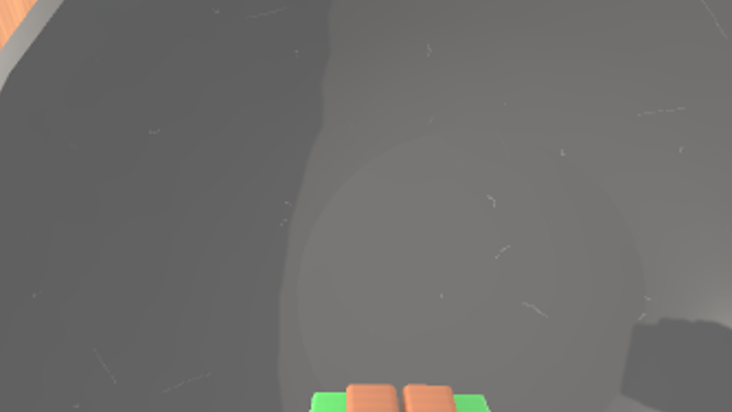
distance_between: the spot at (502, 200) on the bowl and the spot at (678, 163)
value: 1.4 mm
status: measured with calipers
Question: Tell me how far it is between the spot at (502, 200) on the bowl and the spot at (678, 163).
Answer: That 1.4 mm doesn't fit this picture. I'd estimate 34 mm.

